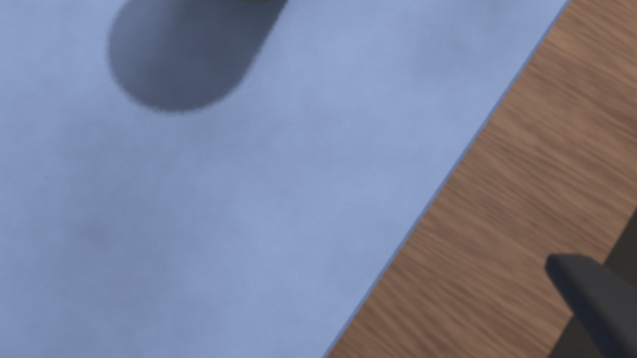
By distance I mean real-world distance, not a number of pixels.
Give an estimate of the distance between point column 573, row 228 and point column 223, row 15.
From point column 573, row 228 to point column 223, row 15 it is 82.1 centimeters.
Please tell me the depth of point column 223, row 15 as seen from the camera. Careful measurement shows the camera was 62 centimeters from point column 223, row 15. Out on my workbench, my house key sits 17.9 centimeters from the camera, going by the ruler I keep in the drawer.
In camera coordinates, point column 223, row 15 has a depth of 62 centimeters.
